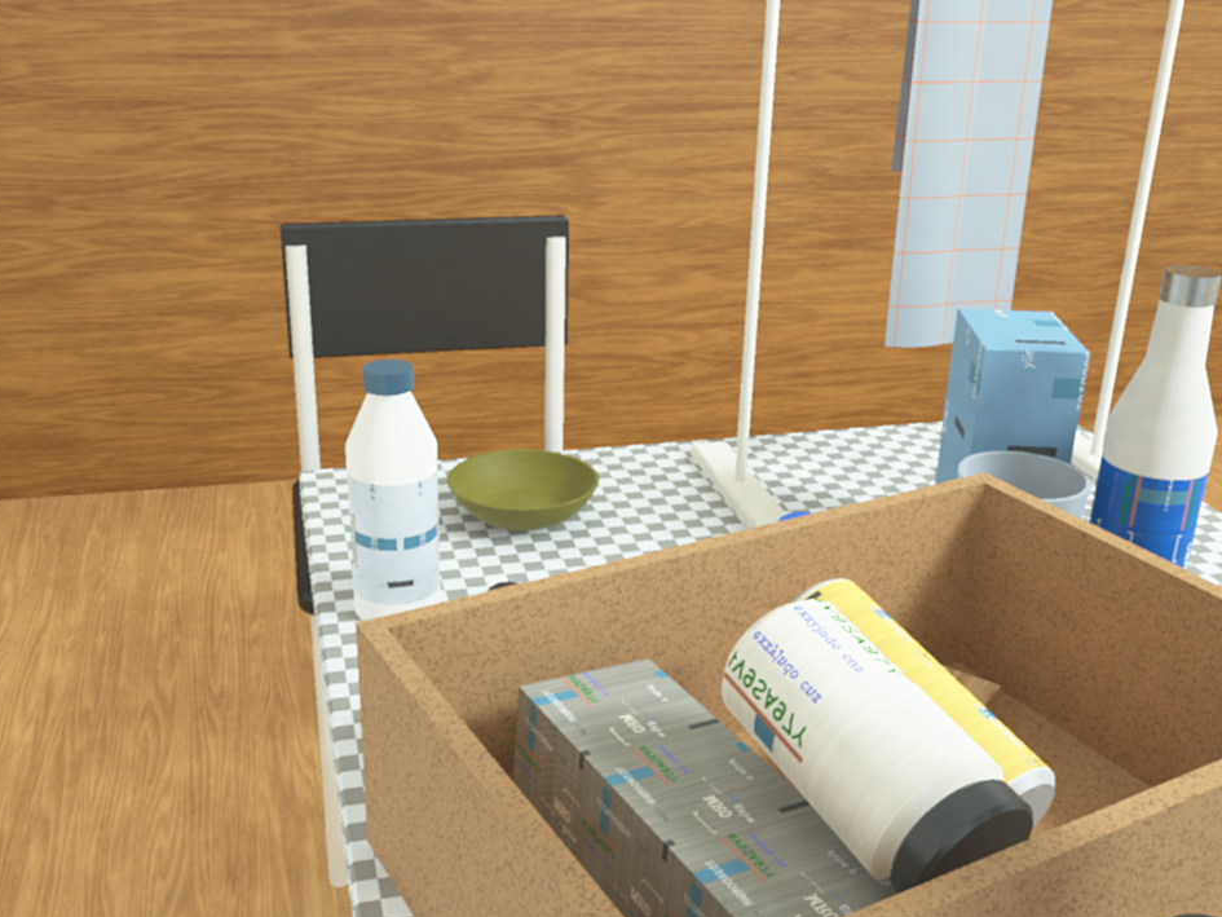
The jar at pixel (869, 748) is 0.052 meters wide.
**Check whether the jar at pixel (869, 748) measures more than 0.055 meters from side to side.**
No.

